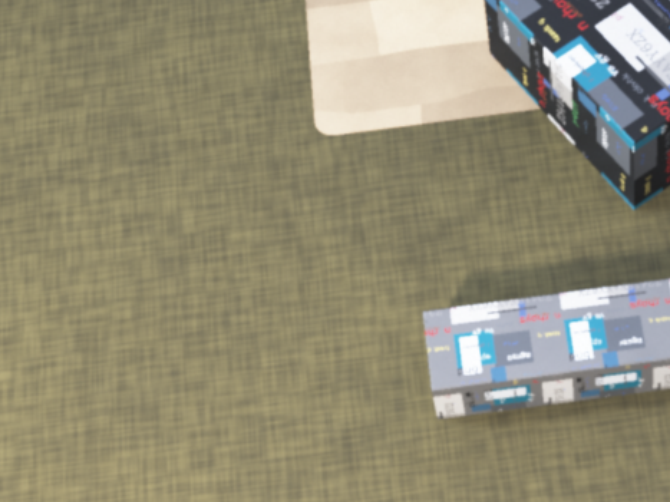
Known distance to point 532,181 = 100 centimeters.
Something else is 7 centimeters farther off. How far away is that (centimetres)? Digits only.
107
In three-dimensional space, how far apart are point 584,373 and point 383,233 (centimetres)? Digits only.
14
